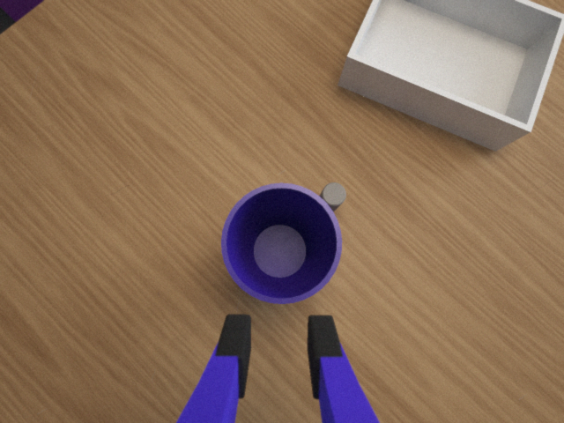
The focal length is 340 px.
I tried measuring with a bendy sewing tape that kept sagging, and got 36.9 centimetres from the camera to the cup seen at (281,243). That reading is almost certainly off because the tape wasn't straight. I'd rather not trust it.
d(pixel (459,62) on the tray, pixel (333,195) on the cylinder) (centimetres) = 18.3
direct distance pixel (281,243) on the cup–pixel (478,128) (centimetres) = 18.6
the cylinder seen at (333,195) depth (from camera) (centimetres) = 24.9
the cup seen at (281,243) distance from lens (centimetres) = 27.2
